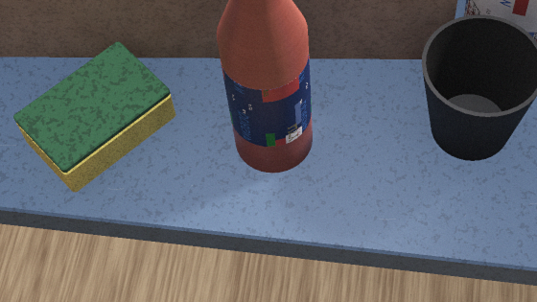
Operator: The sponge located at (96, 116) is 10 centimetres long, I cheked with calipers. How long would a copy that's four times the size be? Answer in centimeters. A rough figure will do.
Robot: It works out to 40 centimetres.
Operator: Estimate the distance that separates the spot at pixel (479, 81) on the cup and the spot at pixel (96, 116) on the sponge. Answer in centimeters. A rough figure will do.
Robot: The 3D distance between the spot at pixel (479, 81) on the cup and the spot at pixel (96, 116) on the sponge comes to 28 centimetres.
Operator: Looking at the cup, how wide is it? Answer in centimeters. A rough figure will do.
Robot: The cup has a width of 8 centimetres.
